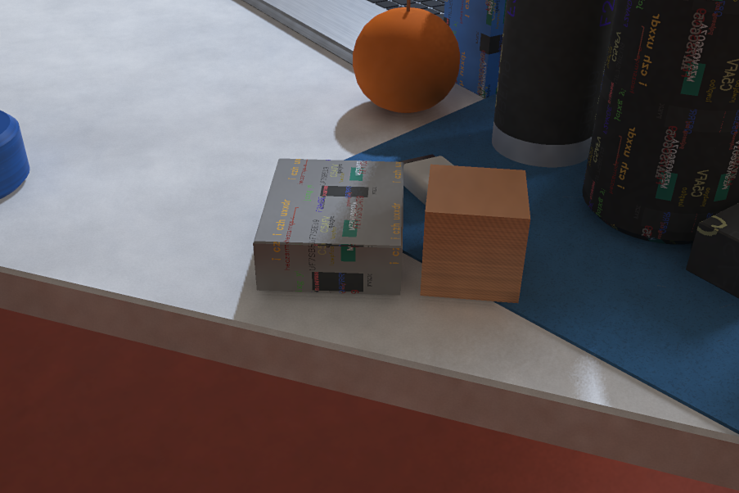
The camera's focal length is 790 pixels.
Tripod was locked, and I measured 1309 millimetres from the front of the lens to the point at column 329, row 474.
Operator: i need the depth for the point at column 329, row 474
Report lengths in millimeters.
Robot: 1309 millimetres from the camera.
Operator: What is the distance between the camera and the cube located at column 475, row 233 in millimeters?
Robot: 423 millimetres from the camera.
